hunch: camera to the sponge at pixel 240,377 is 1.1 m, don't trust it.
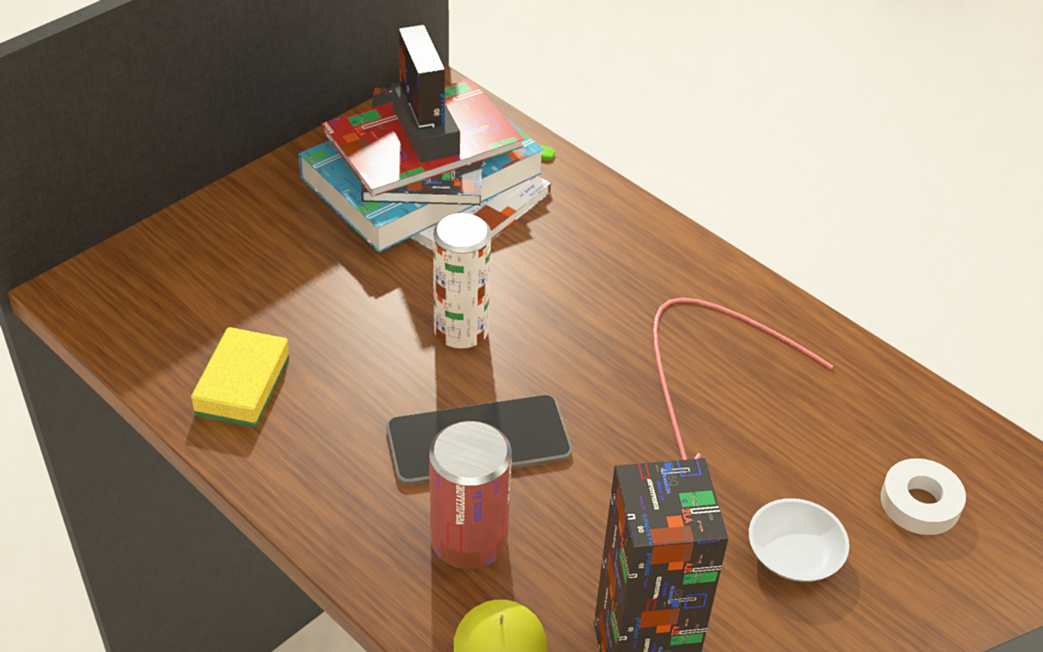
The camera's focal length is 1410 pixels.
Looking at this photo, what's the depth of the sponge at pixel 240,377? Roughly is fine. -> about 1.3 m
